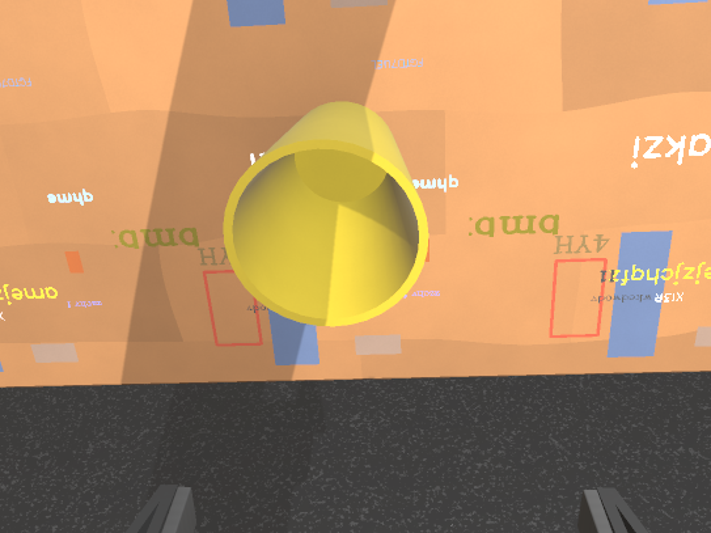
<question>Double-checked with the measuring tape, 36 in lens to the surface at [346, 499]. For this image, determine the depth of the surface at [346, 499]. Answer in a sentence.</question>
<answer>The answer is 36 in.</answer>
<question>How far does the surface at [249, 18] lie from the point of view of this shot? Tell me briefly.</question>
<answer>15 in from the camera.</answer>
